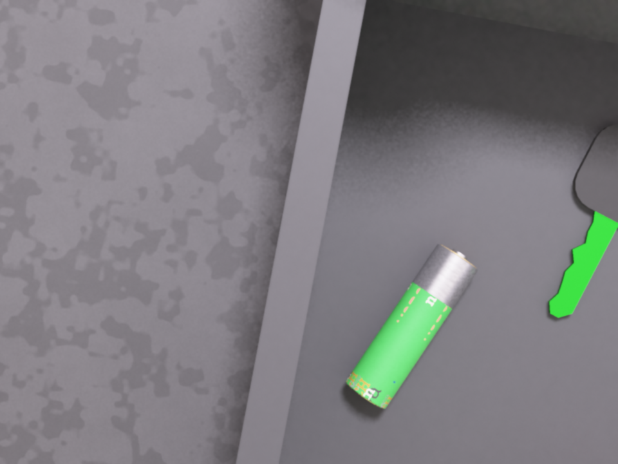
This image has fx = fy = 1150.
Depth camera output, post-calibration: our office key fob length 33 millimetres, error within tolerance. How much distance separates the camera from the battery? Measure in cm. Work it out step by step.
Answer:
Real size ~ 5.1 cm
Endpoints: (363, 397), (460, 253)
Size in the image = sqrt((460 - 363)**2 + (397 - 253)**2) = 174 px
Distance = focal length * real size / size in the image = 1150 * 5.1 / 174 = 33.7 cm
